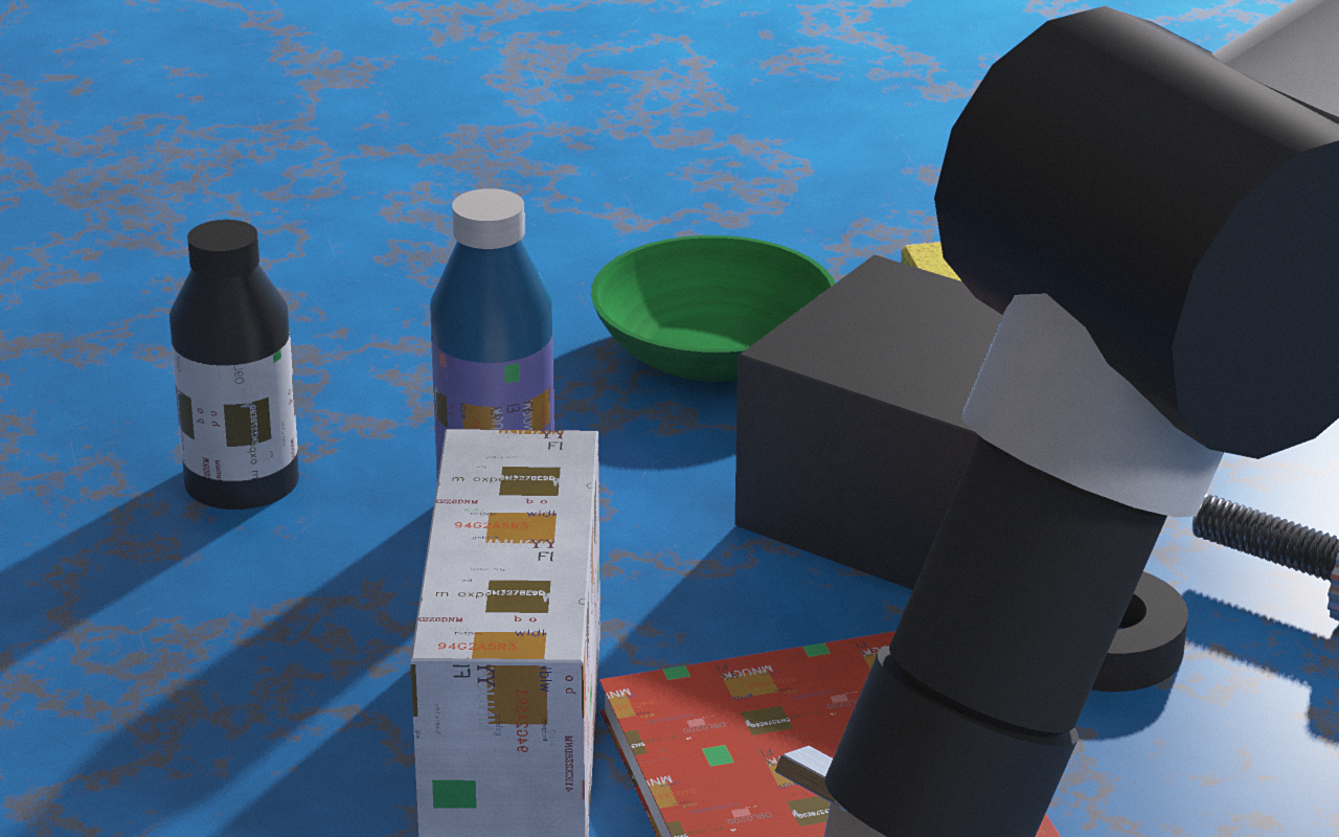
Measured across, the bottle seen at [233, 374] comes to 5cm.
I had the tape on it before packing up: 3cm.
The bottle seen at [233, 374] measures 3cm across.
